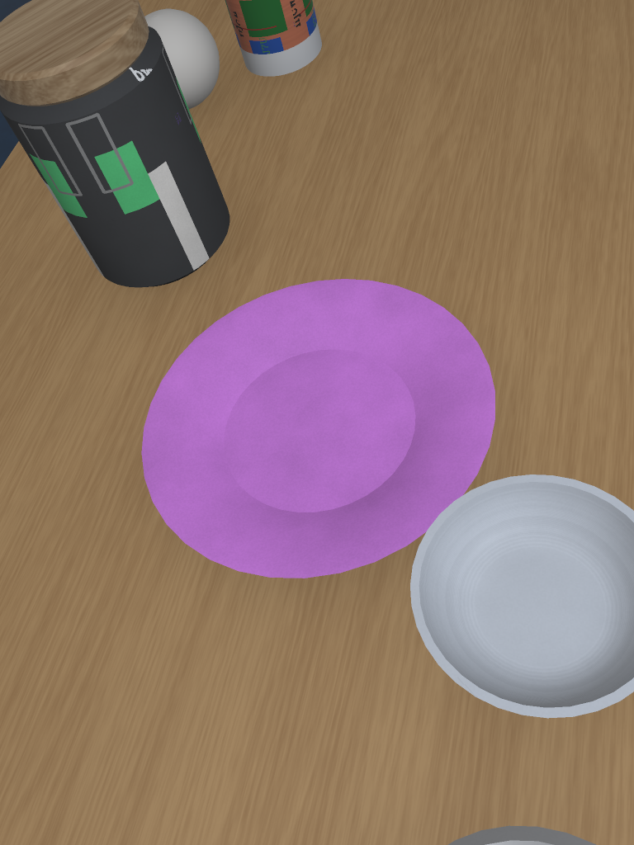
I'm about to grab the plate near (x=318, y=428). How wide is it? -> 5.7 in
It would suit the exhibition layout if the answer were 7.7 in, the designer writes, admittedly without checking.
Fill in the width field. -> 5.7 in
